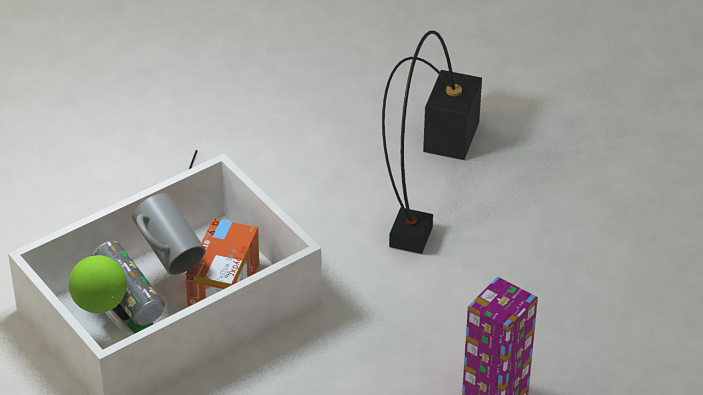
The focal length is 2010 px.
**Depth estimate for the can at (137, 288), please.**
2.9 m

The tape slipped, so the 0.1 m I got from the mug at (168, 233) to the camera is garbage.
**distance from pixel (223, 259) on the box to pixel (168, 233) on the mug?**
0.1 m

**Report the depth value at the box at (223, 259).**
3 m

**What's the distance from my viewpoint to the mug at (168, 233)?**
2.9 m

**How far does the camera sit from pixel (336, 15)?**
3.6 m

